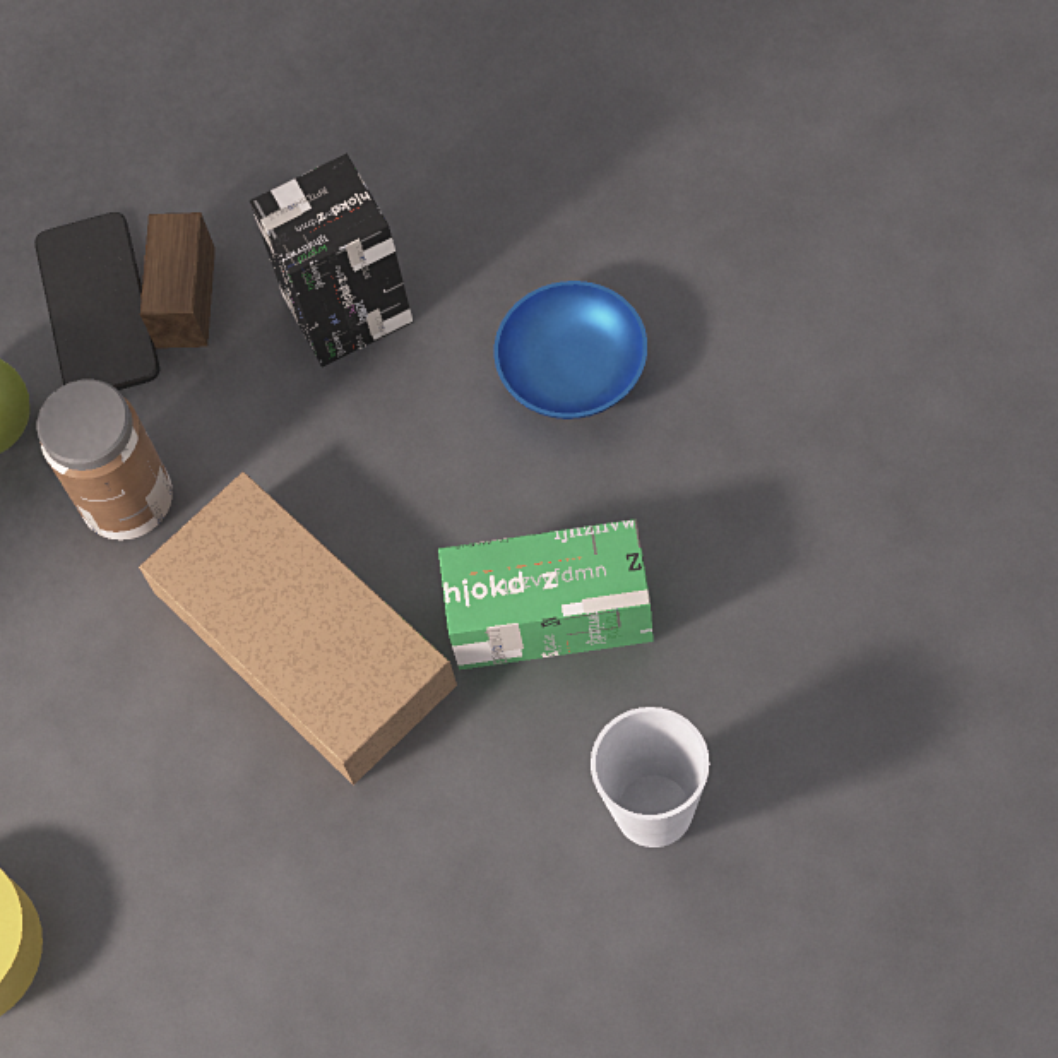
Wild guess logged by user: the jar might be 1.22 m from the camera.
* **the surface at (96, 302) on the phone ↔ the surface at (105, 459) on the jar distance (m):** 0.22
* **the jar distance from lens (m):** 1.53
